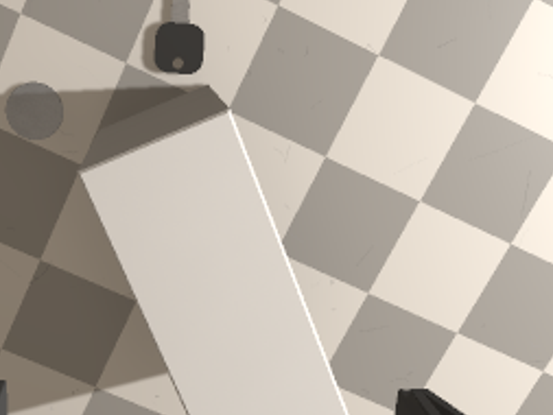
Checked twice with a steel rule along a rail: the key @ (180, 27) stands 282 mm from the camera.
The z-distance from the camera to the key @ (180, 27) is 282 mm.
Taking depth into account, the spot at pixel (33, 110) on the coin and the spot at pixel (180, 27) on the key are 63 mm apart.
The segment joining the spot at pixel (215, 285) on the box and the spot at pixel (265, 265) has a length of 15 mm.
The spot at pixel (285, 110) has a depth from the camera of 298 mm.
